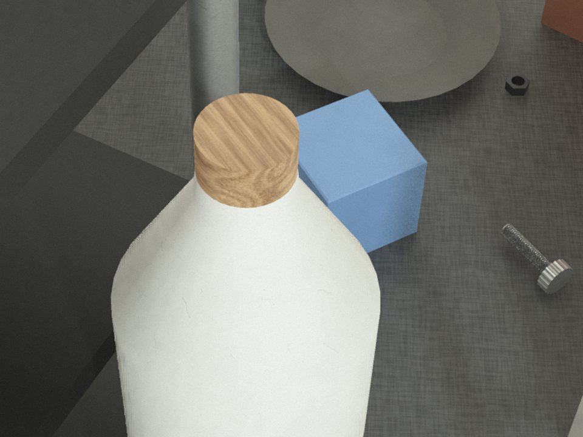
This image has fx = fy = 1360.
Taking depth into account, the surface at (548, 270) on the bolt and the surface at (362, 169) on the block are 4.5 inches apart.
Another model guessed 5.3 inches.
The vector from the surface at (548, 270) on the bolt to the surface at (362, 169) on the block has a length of 4.5 inches.
